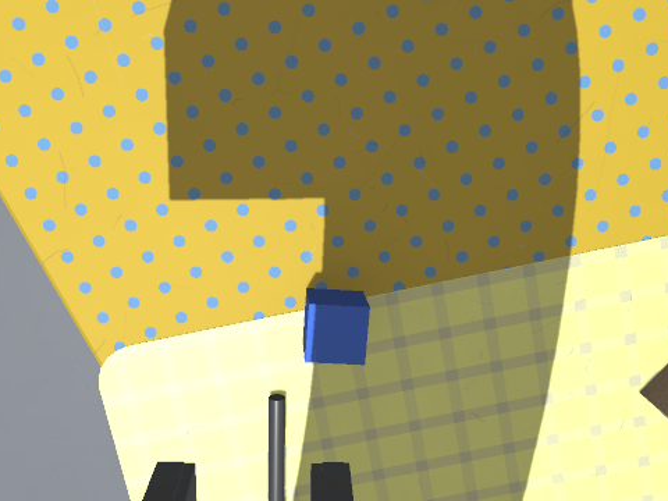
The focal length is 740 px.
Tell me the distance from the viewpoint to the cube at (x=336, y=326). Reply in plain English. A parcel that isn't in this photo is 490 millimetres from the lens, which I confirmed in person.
Maybe 273 millimetres.
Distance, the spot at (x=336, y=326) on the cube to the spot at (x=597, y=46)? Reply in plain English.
Somewhere around 143 millimetres.
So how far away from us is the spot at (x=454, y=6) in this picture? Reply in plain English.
Somewhere near 274 millimetres.
